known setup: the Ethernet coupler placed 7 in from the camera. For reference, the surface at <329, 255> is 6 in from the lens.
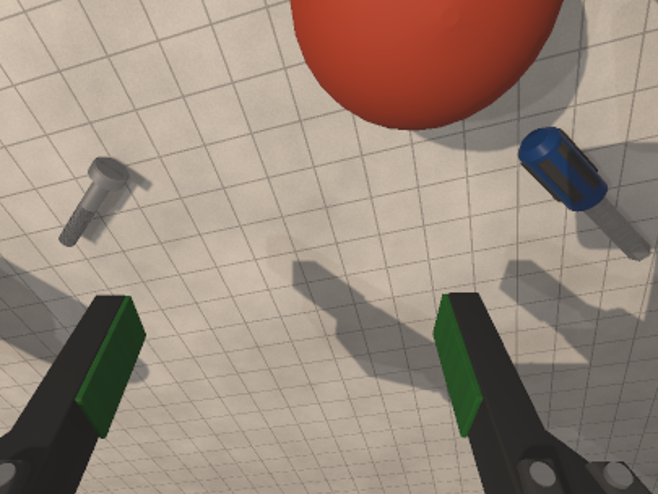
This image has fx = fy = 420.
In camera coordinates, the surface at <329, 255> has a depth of 6 in.
